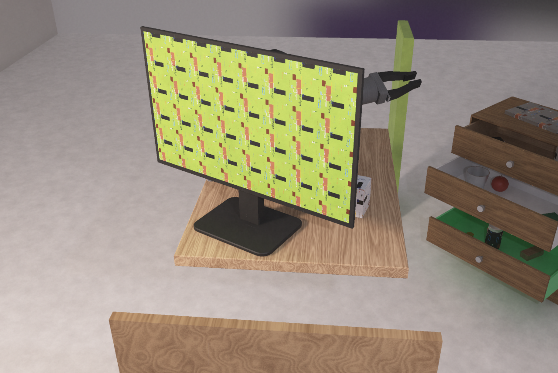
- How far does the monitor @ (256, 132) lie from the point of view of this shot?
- Approx. 123.9 cm
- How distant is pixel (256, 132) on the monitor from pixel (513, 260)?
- Approx. 139.8 cm
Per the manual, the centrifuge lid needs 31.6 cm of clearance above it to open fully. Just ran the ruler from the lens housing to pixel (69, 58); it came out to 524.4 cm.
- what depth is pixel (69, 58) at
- 524.4 cm
